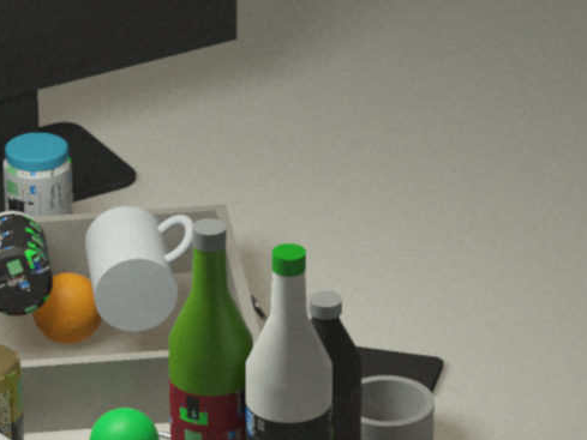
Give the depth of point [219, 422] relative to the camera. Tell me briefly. Roughly 2.8 m.
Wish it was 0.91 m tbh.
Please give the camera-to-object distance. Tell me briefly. 2.8 m, roughly.
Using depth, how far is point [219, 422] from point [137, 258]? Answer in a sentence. It's about 0.31 m.
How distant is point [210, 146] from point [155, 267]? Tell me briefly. Straight line: 0.49 m.
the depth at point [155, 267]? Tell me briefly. 3.07 m or so.
